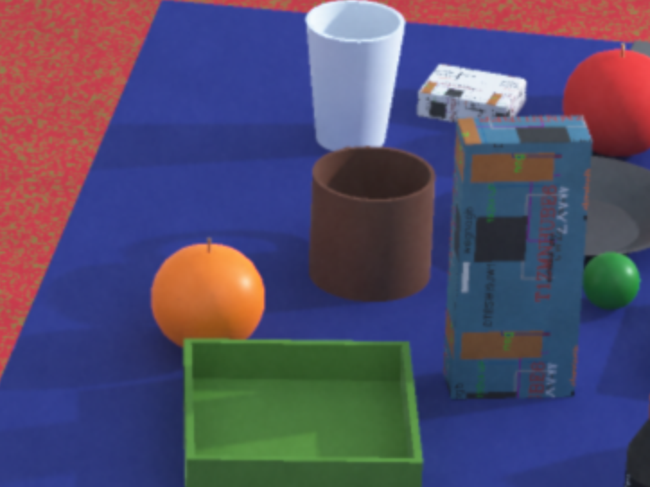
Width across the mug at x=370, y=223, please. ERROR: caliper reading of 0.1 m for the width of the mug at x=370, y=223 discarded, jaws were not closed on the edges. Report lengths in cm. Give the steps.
Distance ≈ 321.3 cm
Opposite edges: (312, 221), (432, 226)
Size in the image = √((432 - 312)² + (226 - 221)²) = 120 px
Focal length ≈ 4640 px
Physical size = distance × size in the image / focal length = 321.3 × 120 / 4640 = 8.3 cm
